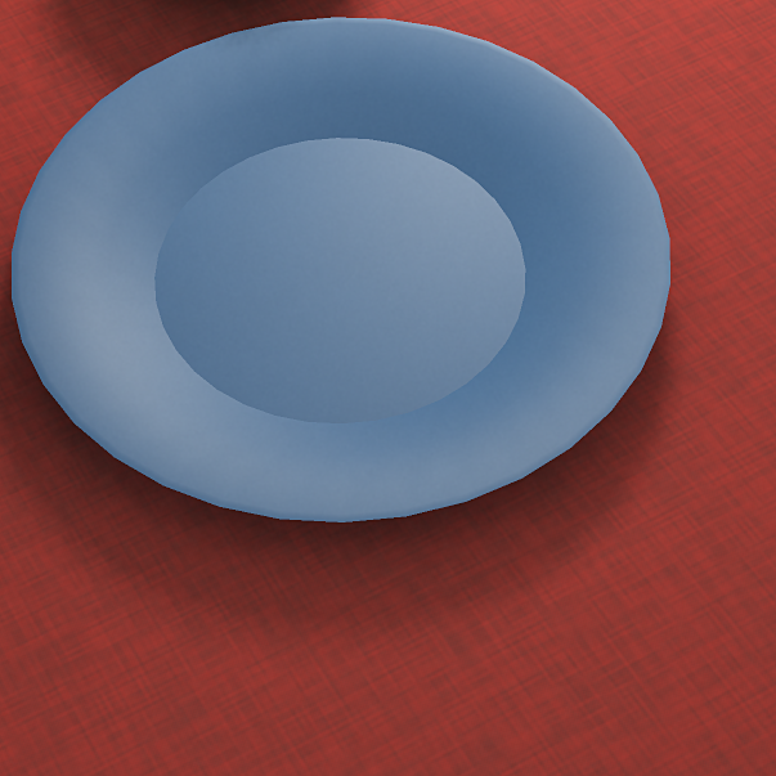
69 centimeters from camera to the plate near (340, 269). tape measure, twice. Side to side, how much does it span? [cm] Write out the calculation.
Distance from the camera = 69.0 cm (given)
Edge pixels: (12, 269), (669, 269)
Size in pixels = 669 - 12 = 657 px
Focal length: about 2100 px
Real size = distance from the camera * size in pixels / focal length = 69.0 * 657 / 2100 = 21.6 cm
